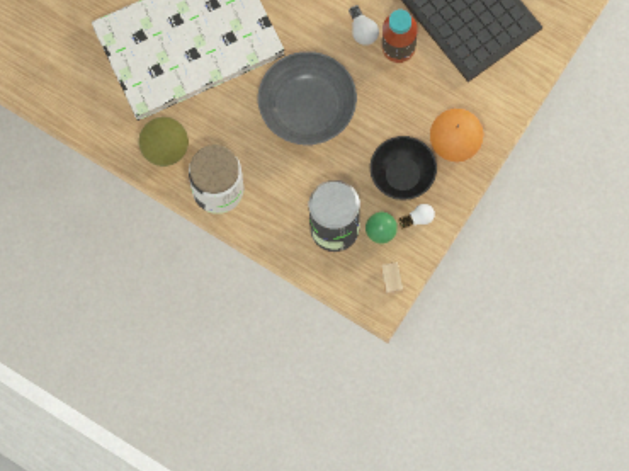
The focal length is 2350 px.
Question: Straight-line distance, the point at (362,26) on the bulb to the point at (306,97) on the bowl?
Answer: around 0.12 meters

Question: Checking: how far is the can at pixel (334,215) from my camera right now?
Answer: around 3.04 meters

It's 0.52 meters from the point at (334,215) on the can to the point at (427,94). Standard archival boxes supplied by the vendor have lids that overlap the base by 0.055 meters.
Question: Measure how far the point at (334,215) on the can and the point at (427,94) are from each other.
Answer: 0.52 meters

